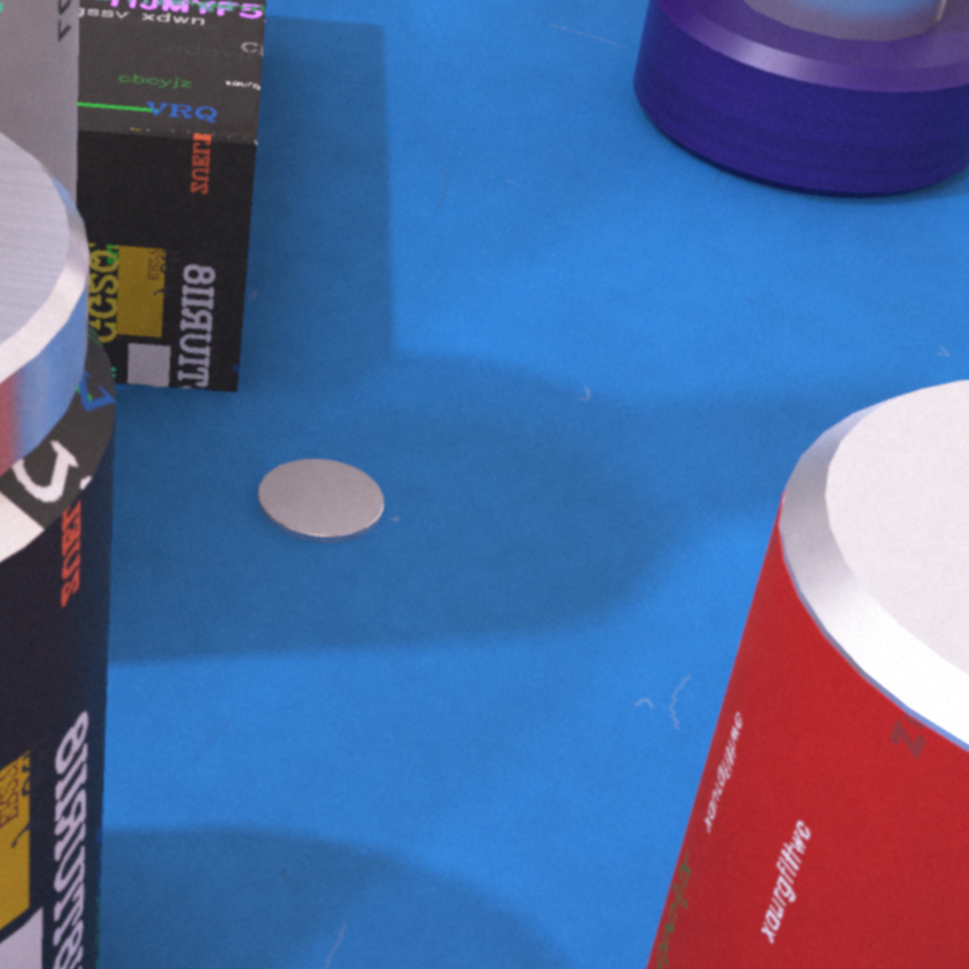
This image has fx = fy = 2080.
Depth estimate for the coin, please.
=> Roughly 0.4 m.
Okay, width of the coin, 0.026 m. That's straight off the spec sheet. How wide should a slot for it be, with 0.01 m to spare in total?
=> It works out to 0.036 m.
